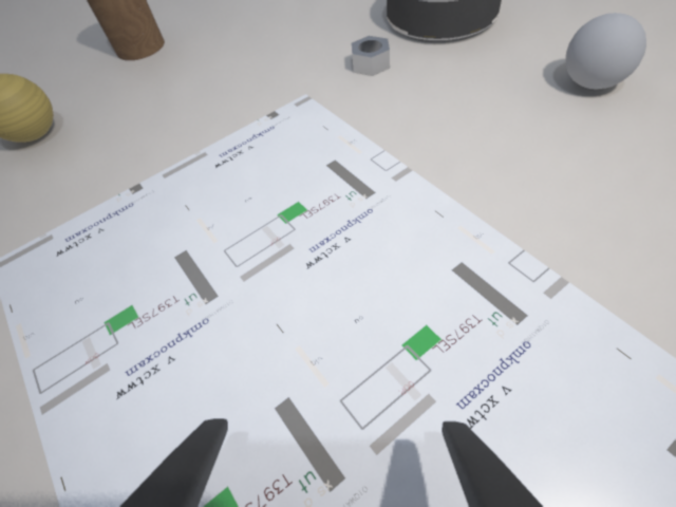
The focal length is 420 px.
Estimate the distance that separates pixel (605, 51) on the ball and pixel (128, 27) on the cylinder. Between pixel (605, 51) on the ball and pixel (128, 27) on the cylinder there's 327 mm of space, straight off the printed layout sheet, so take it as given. 327 mm
